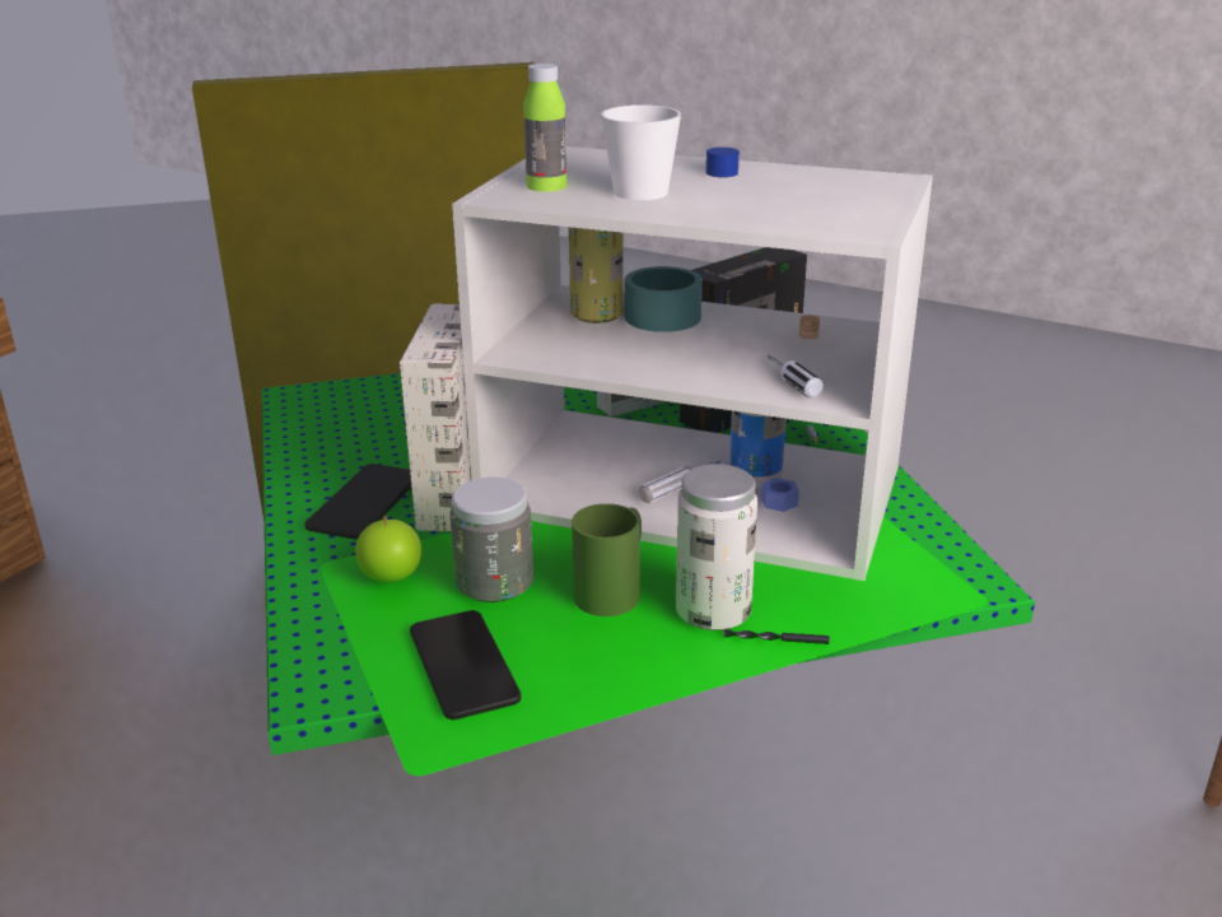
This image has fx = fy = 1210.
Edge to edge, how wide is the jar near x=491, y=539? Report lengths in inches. 3.1 inches
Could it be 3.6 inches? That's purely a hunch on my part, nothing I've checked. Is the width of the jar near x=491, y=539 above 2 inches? Yes
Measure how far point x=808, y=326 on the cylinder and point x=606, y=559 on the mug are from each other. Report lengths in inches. 15.1 inches
